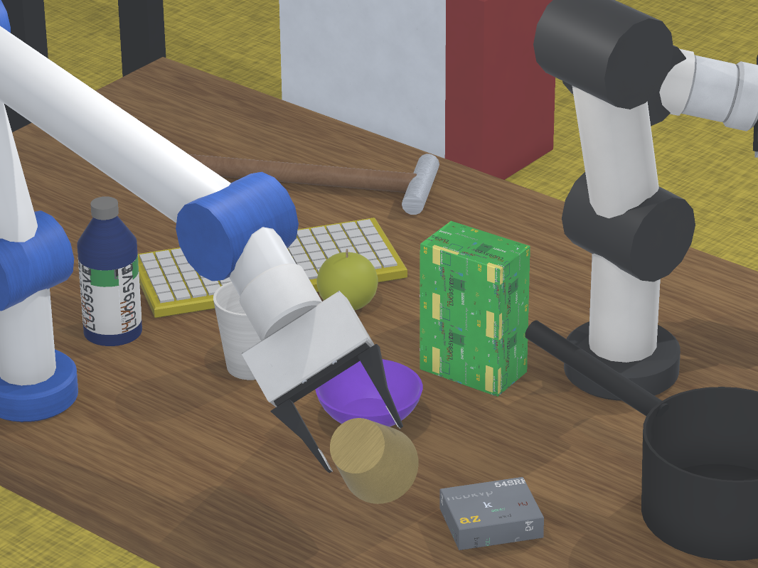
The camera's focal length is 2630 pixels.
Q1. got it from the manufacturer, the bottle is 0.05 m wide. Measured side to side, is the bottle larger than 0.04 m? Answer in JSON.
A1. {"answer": true}

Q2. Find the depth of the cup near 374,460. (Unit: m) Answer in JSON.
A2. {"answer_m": 1.82}

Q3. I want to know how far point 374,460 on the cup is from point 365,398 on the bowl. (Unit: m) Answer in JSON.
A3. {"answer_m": 0.33}

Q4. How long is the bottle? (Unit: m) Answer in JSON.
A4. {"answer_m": 0.13}

